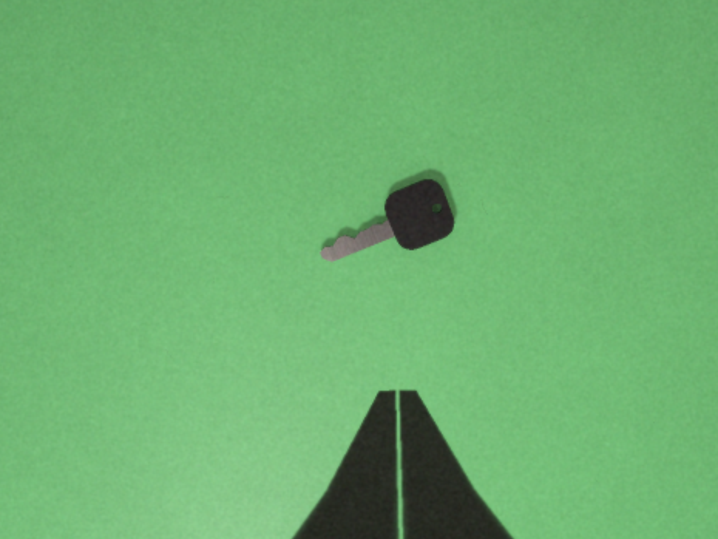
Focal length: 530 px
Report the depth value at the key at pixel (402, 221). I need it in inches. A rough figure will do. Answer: Depth: 8 in.
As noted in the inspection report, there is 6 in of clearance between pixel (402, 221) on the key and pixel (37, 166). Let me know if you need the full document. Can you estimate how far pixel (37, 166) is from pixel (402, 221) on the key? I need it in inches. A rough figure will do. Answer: Using the given value, 6 in.
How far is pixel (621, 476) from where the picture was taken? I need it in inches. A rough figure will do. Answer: That's 10 in.
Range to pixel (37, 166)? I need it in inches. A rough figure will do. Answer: It's 9 in away.
